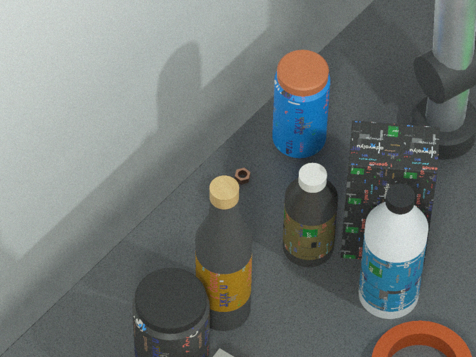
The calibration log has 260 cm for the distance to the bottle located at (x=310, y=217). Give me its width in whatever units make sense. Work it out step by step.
Depth ~ 260.0 cm (your figure)
Edges: (284, 213), (336, 216)
Apparent span = sqrt((336 - 284)**2 + (216 - 213)**2) = 52 px
Focal length ~ 2260 px
Actual span = depth * apparent span / focal length = 260.0 * 52 / 2260 = 6.0 cm
